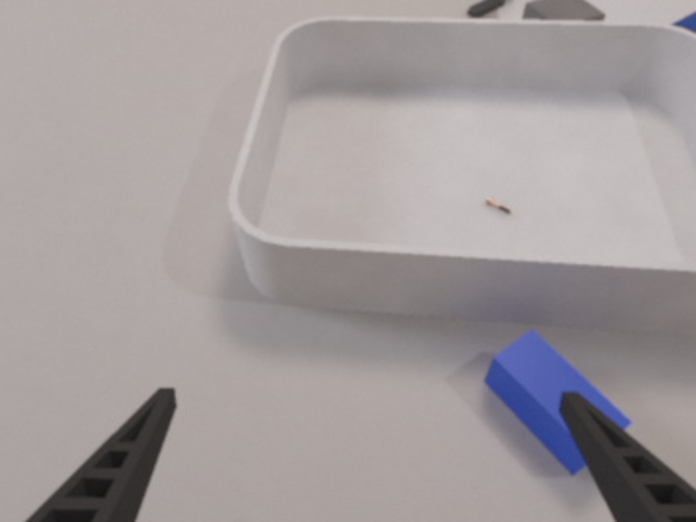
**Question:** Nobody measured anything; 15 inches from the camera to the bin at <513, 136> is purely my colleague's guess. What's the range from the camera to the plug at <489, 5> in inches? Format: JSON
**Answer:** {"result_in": 19}

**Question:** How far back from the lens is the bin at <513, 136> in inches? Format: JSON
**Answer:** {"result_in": 15.2}

